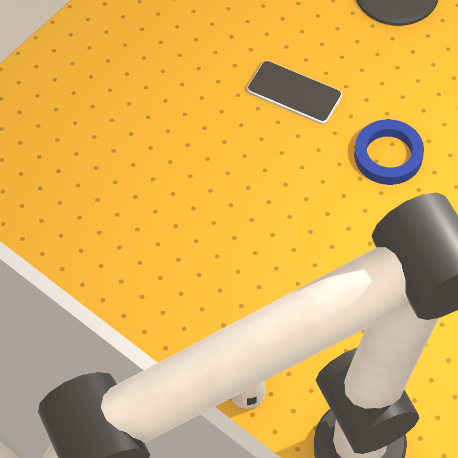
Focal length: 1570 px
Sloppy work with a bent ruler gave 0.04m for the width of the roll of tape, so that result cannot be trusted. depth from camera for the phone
2.66m

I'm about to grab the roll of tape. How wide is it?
0.11m

